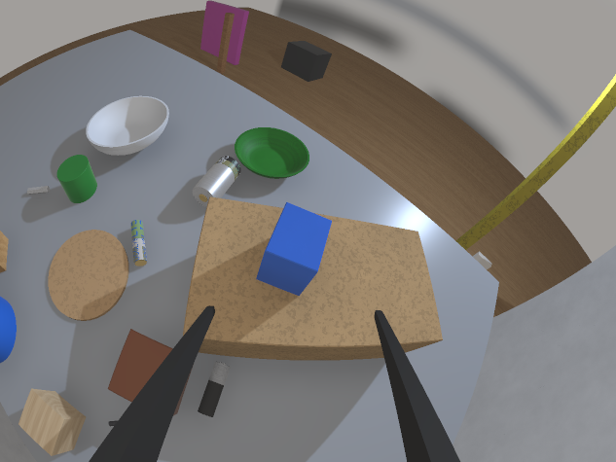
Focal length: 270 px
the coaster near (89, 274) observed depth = 20.8 cm
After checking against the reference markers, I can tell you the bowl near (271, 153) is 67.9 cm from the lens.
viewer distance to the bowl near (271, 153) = 67.9 cm
